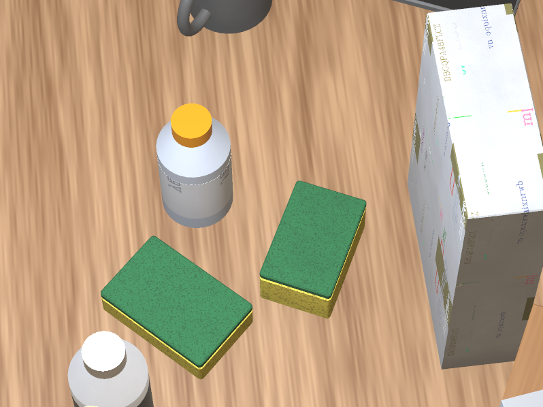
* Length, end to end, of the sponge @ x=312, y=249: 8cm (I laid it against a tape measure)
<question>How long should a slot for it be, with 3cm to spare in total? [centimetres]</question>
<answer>That would be 11cm.</answer>
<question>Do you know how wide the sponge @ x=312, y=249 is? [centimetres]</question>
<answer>The sponge @ x=312, y=249 has a width of 5cm.</answer>
